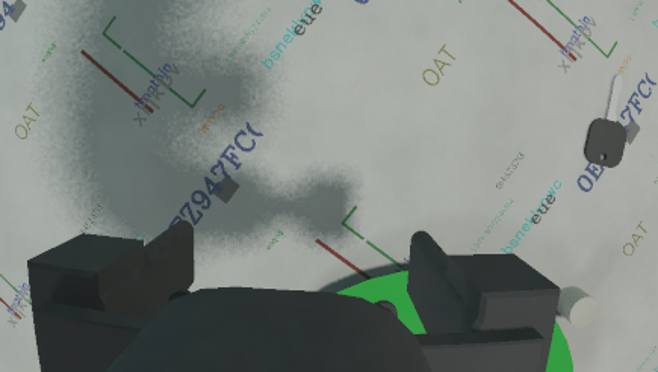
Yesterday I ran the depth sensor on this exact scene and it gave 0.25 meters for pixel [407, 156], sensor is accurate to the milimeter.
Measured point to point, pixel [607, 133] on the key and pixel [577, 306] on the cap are 0.1 meters apart.
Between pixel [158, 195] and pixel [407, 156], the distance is 0.13 meters.
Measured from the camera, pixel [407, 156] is 0.25 meters away.
